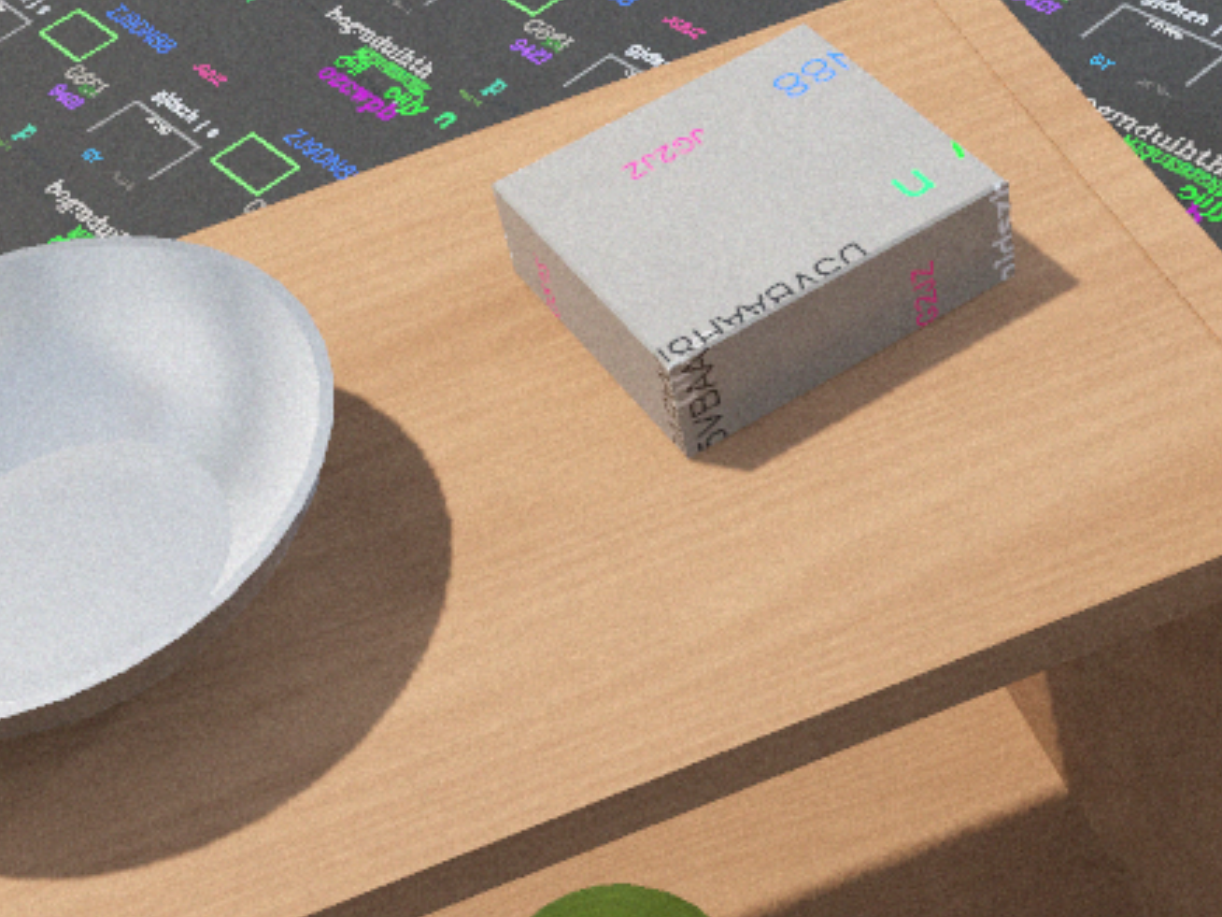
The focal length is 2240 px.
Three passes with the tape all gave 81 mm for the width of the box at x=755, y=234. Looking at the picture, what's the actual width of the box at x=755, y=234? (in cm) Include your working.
Actual span = 8.1 cm (your figure)
So the width is 8.1 cm.
